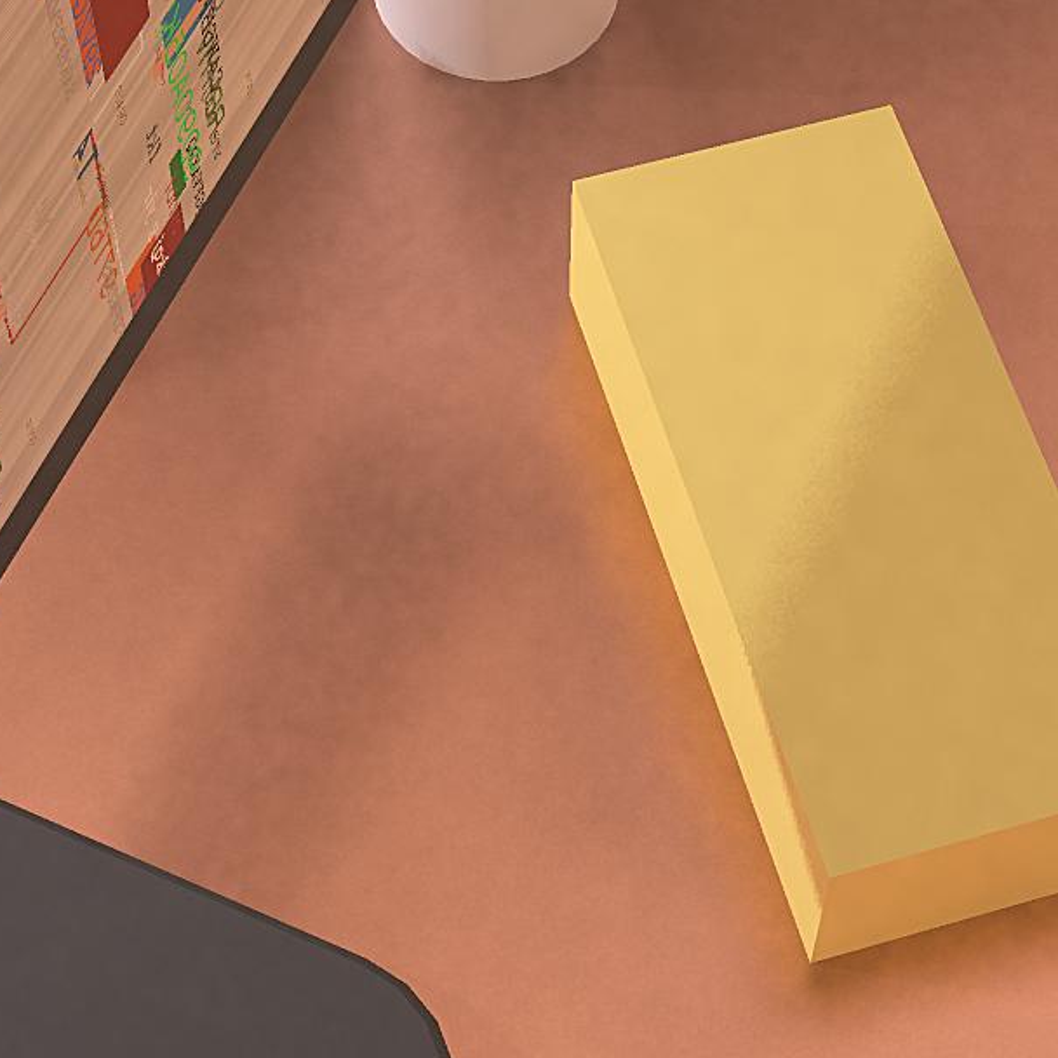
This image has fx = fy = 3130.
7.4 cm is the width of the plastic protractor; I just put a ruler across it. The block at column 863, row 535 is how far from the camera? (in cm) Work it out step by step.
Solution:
True span ≈ 6.7 cm
Opposite edges: (675, 590), (1042, 458)
Span in pixels = √((1042 − 675)² + (590 − 458)²) = 390 px
Depth = focal length × true span / span in pixels = 3130 × 6.7 / 390 = 53.8 cm
